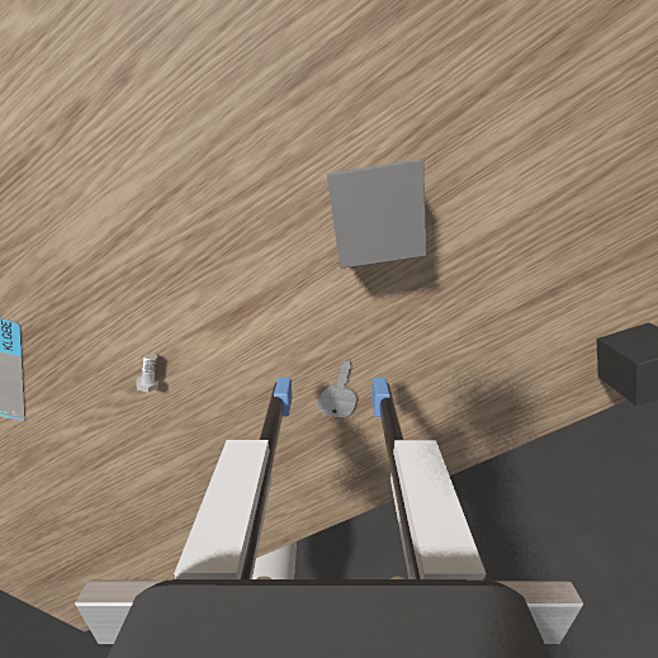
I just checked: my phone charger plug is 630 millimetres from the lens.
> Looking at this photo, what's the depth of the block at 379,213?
148 millimetres.
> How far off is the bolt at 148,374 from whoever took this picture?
224 millimetres.
